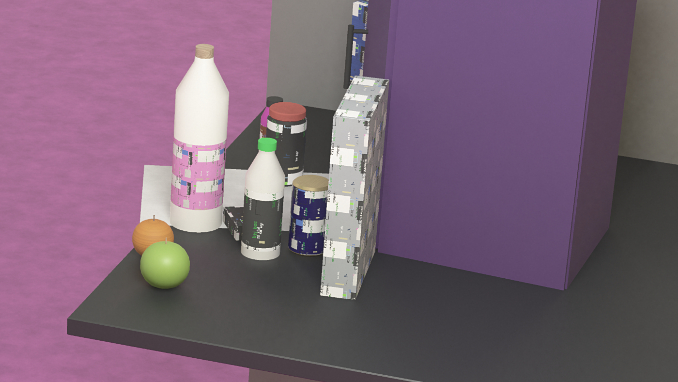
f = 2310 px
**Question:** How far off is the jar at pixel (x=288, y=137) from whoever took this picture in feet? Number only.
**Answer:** 13.2

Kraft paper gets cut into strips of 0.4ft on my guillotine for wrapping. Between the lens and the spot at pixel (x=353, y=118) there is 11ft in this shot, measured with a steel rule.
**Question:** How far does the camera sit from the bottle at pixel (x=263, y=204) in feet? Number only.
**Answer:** 11.6

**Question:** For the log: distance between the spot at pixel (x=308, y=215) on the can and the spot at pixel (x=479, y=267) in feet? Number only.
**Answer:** 0.9

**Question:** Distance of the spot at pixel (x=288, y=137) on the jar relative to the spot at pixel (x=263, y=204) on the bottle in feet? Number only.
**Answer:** 1

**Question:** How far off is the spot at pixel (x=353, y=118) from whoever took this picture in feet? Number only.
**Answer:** 11

